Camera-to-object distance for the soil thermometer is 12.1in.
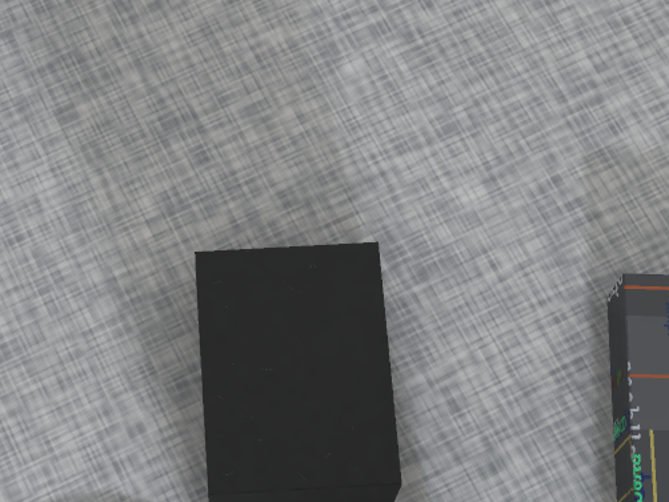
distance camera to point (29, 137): 34.7in
